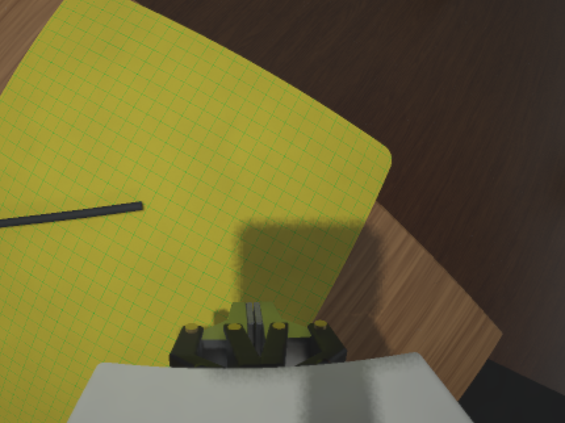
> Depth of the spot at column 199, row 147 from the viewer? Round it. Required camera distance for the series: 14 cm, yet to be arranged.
17 cm
